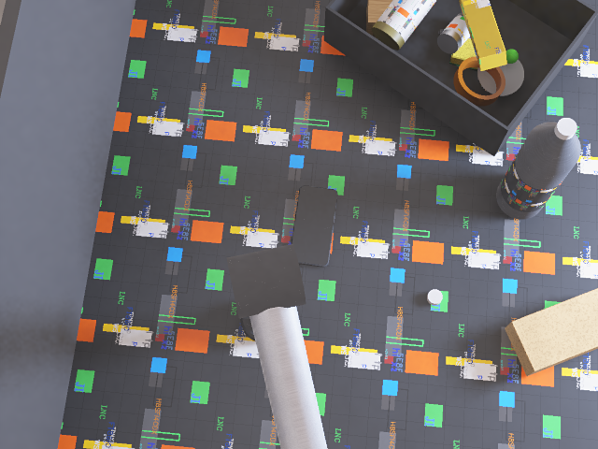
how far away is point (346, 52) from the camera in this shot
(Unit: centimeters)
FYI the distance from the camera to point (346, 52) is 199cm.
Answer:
199cm
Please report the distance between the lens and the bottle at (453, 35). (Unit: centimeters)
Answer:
188cm
